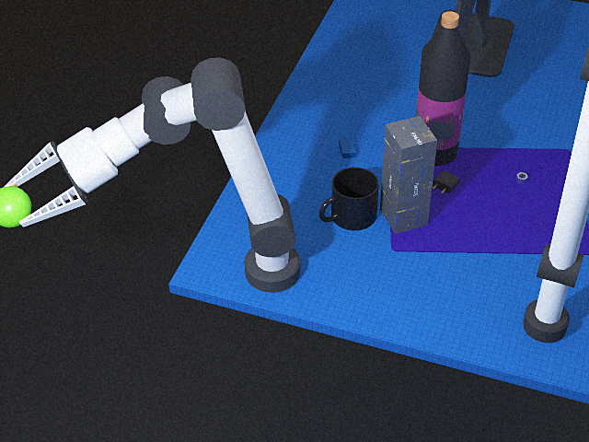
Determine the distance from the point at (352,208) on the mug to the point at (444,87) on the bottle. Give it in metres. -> I'd say 0.28 metres.
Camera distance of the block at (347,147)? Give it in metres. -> Close to 1.97 metres.
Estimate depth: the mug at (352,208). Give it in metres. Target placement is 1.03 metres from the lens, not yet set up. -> It's about 1.79 metres away.
